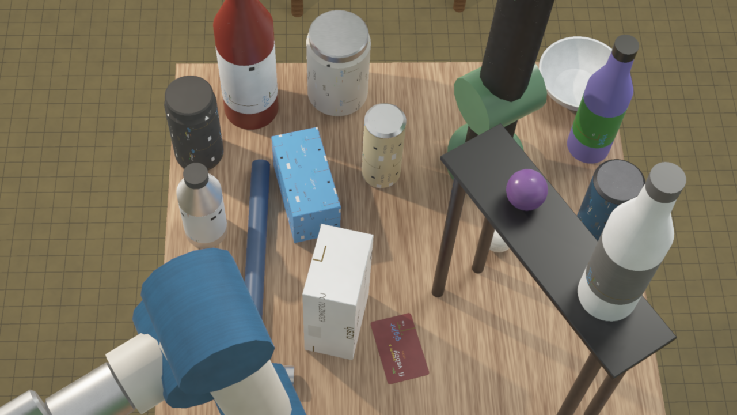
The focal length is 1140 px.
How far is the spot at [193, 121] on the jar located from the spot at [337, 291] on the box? 0.31 m
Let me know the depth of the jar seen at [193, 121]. 1.44 m
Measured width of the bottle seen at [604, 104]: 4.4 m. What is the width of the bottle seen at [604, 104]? 4.4 m can't be right. It looks like about 0.06 m.
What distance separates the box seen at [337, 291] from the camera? 1.29 m
